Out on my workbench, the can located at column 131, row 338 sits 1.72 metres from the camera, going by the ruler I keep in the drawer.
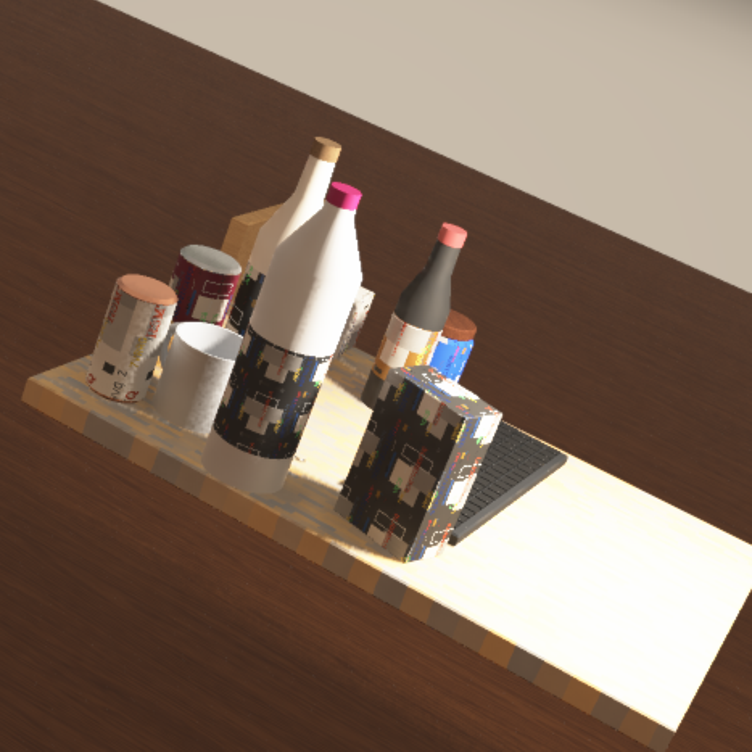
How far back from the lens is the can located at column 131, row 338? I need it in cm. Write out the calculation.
Distance from the camera ≈ 172.0 cm (as stated)
Answer: 172.0 cm
